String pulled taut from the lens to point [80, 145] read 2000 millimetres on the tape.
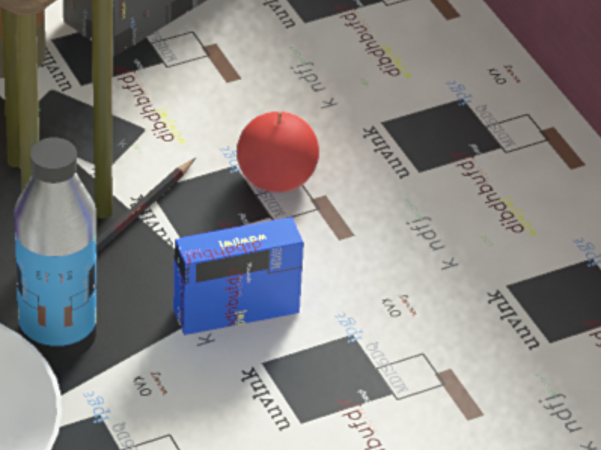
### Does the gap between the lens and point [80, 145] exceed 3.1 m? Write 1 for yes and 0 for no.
0

